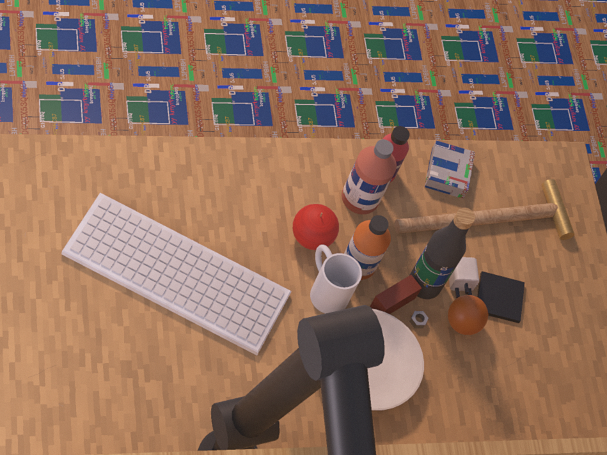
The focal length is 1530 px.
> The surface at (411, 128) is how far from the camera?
The surface at (411, 128) sits about 11.7 ft away.
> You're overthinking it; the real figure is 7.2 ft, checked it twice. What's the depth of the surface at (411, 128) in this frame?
That's 7.2 ft.
